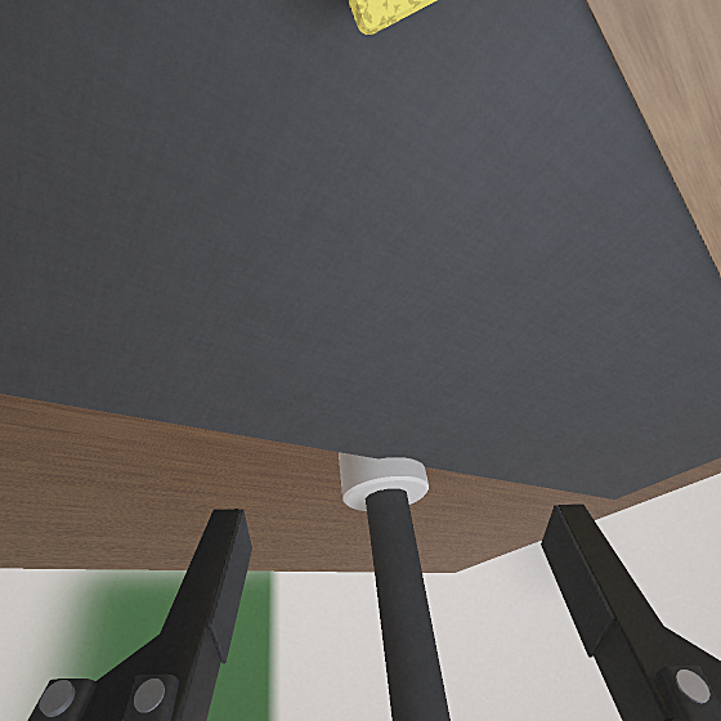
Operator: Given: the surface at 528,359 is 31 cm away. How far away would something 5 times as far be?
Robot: 155 cm
